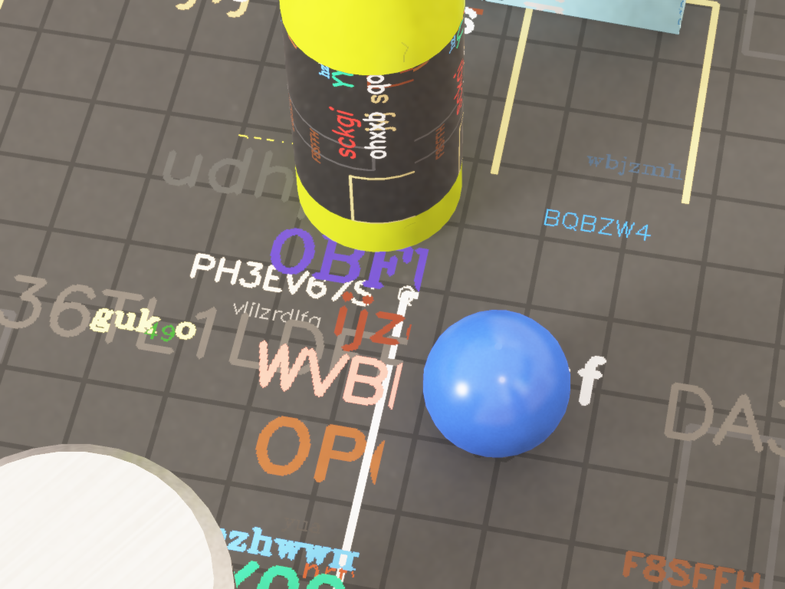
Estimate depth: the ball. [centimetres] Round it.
approximately 57 cm

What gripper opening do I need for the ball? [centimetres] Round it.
approximately 4 cm

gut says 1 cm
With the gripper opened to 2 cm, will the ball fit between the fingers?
nope

